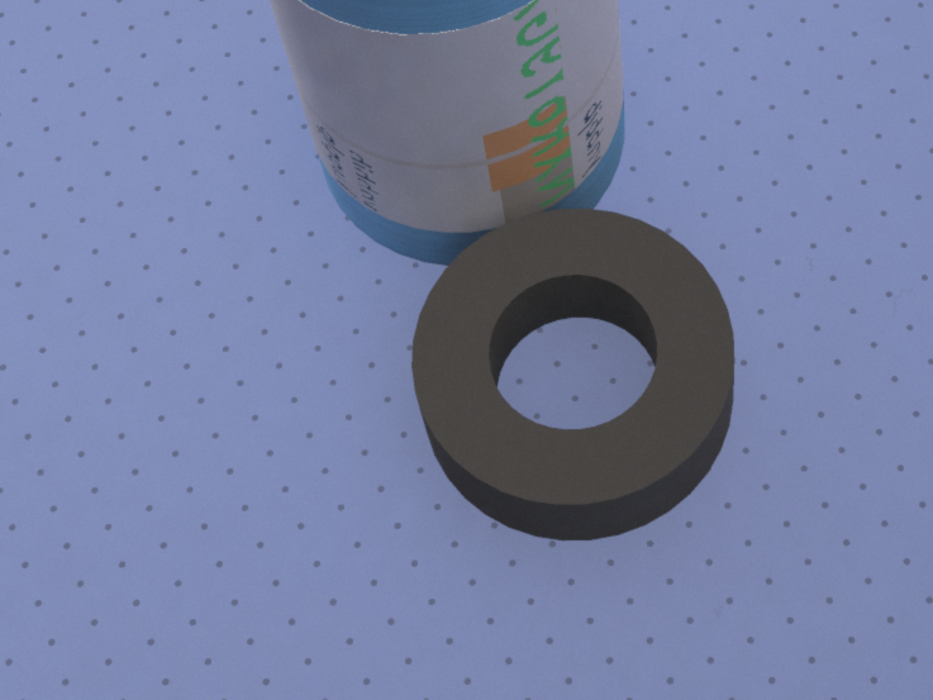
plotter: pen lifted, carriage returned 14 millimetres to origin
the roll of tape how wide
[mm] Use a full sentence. Width-wise, the roll of tape comes in at 60 millimetres.
